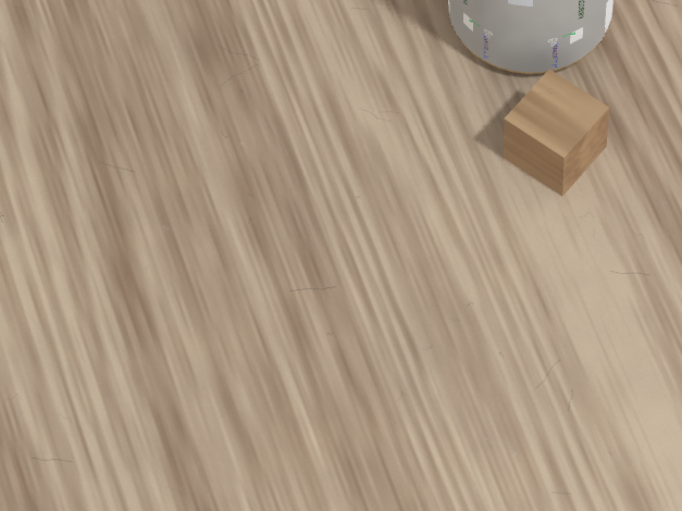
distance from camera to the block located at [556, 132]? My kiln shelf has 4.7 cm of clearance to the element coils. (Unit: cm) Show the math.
True size ≈ 3.0 cm
Edge pixels: (516, 106), (595, 158)
Apparent size = sqrt((595 - 516)^2 + (158 - 106)^2) = 95 px
Focal length ≈ 2740 px
Depth = focal length * true size / apparent size = 2740 * 3.0 / 95 = 86.5 cm
